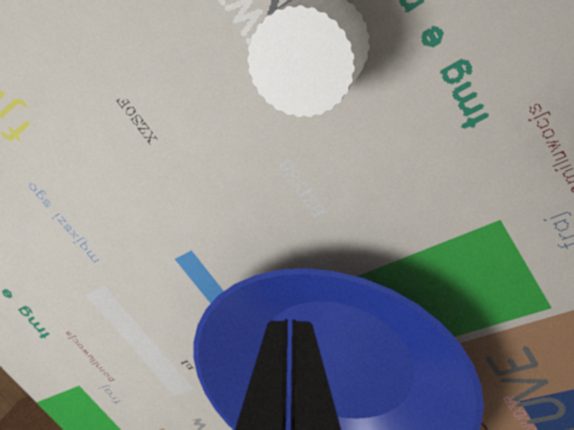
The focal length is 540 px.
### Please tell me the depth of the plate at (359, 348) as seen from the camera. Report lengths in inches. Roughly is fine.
approx. 11 inches

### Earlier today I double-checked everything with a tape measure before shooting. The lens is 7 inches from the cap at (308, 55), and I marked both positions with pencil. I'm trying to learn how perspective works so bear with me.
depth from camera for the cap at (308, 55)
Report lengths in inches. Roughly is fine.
7 inches

